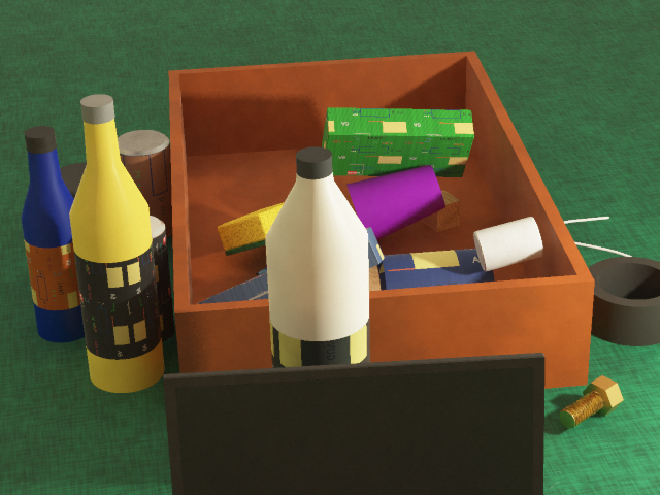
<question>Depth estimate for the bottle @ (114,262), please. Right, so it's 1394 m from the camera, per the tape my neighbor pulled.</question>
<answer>About 1394 mm, going by the photo. Is 1394 m a typo?</answer>
